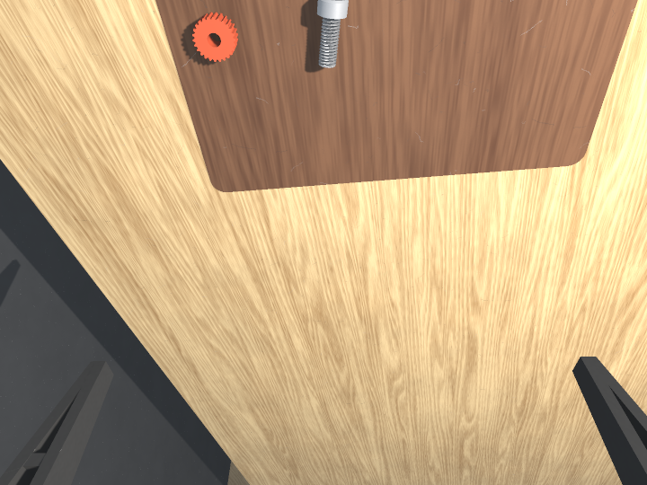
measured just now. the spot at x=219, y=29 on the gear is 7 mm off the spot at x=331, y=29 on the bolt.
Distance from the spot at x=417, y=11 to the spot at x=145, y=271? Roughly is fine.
33cm.

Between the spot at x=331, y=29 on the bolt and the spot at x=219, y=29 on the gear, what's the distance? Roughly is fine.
7 mm can't be right. It looks like about 7cm.

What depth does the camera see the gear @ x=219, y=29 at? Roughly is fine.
28cm.

